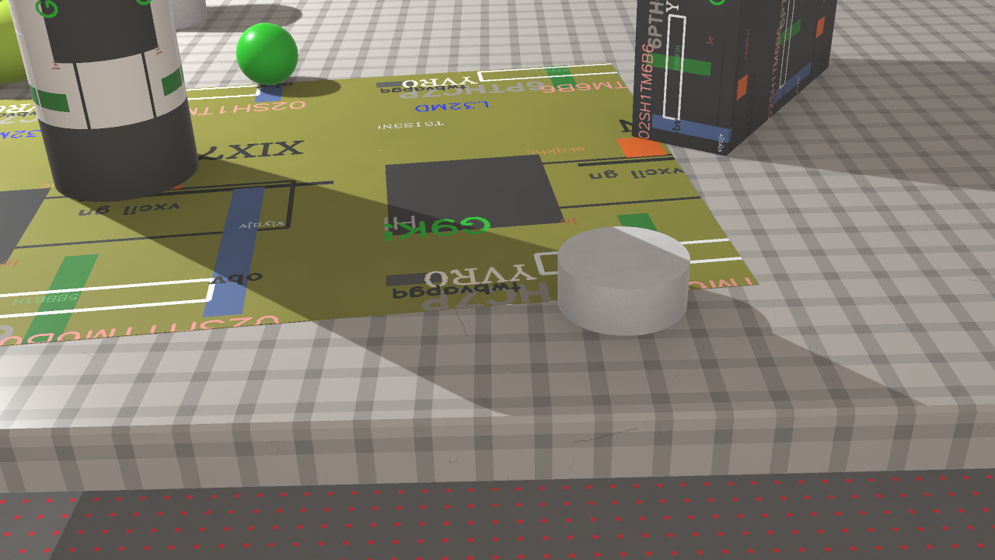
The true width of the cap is 0.052 m.
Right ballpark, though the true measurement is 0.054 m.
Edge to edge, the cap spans 0.054 m.
